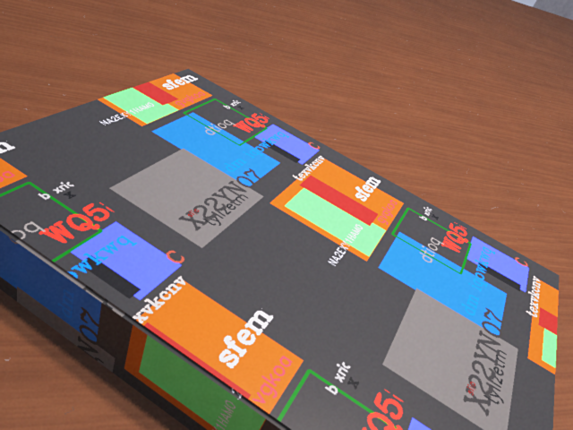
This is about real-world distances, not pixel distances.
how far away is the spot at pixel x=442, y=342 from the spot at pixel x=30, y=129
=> Looks like 15.9 centimetres.
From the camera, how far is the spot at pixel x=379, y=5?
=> Around 61.8 centimetres.
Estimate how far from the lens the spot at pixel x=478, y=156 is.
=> The spot at pixel x=478, y=156 sits about 35.3 centimetres away.
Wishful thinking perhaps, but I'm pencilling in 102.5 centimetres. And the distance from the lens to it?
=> The spot at pixel x=478, y=156 sits about 35.3 centimetres away.
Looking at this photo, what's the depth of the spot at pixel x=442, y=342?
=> Maybe 15.9 centimetres.
